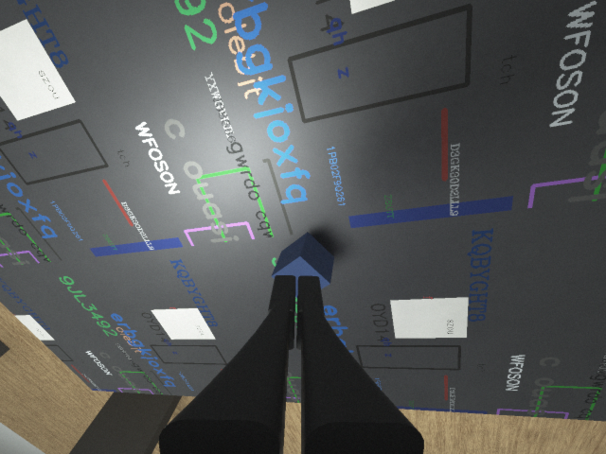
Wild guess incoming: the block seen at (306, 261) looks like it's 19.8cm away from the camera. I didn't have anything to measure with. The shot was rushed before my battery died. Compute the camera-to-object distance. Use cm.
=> 21cm
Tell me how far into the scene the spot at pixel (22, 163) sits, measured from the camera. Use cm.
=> 25.2cm
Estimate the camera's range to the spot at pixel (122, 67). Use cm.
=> 19.3cm
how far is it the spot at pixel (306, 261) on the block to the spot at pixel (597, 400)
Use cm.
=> 32.1cm
